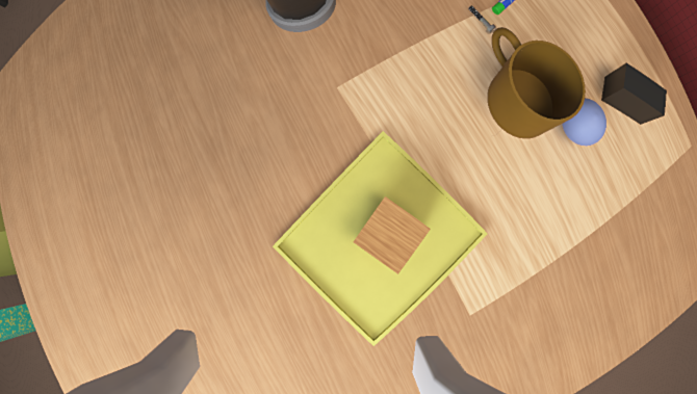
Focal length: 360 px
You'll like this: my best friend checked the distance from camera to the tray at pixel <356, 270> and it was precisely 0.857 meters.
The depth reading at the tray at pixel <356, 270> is 0.857 meters.
